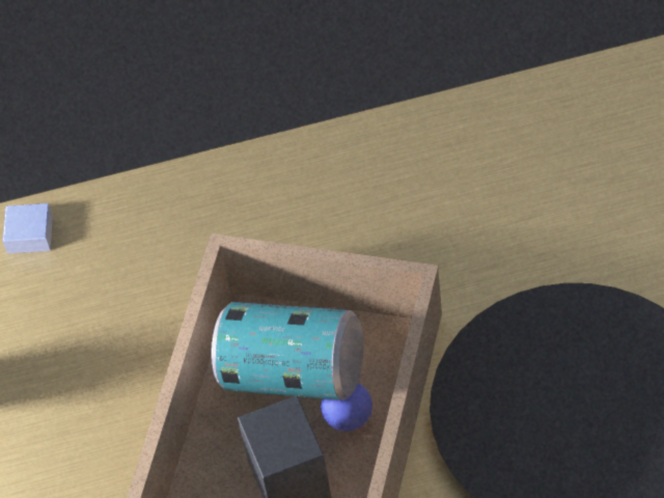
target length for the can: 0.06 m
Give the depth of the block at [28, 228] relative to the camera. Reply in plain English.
The depth is 1.94 m.
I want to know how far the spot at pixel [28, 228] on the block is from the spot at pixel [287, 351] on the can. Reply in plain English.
Roughly 0.33 m in a straight line.
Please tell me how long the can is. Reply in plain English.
around 0.12 m
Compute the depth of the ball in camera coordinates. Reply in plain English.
Roughly 1.78 m from the viewpoint.
